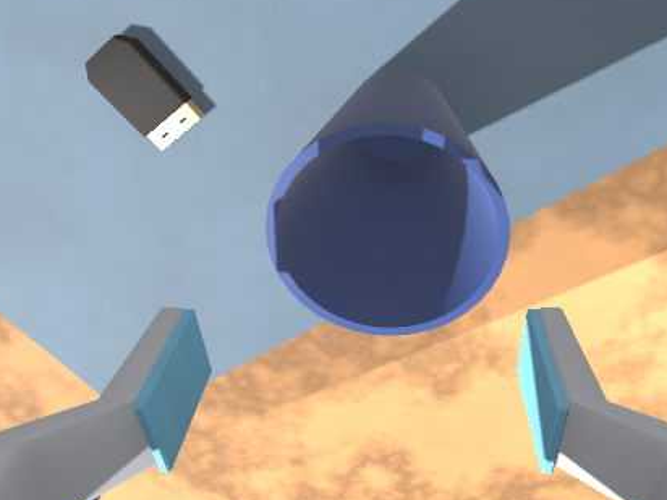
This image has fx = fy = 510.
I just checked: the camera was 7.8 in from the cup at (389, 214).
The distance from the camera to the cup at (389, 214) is 7.8 in.
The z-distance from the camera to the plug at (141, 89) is 9 in.
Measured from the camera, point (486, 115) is 8.7 in away.
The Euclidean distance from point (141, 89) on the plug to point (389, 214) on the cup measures 4.9 in.
